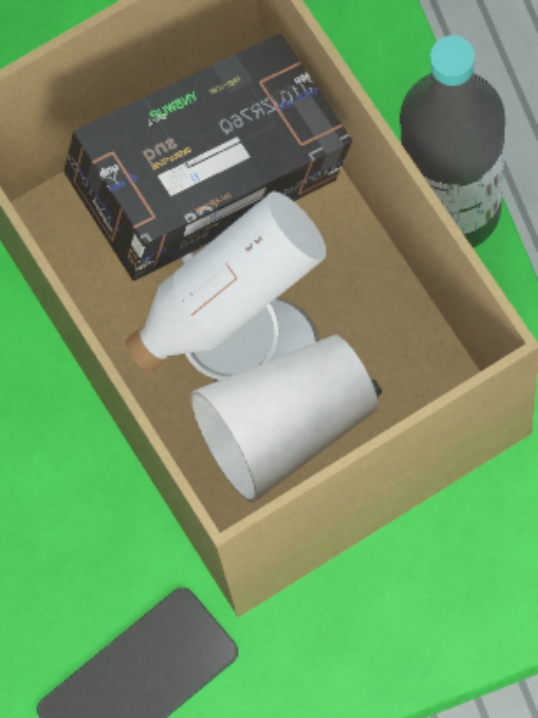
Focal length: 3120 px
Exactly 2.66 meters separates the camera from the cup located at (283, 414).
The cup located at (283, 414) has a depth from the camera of 2.66 meters.
